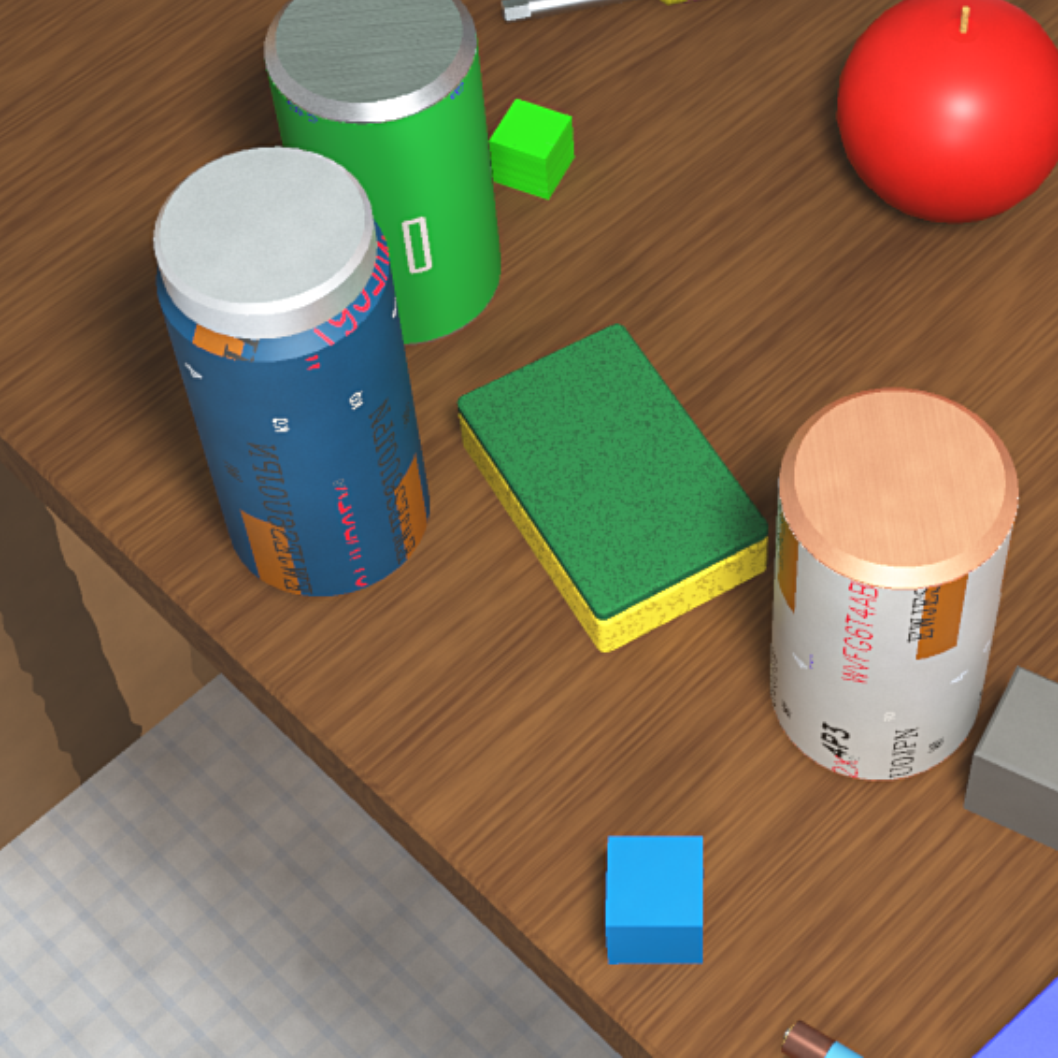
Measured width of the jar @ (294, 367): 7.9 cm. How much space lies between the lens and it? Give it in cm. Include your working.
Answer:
Real size ≈ 7.9 cm (given)
Edges: (189, 403), (402, 339)
Apparent size = √((402 - 189)² + (403 - 339)²) = 222 px
Focal length ≈ 2410 px
Distance from the camera = focal length × real size / apparent size = 2410 × 7.9 / 222 = 85.8 cm
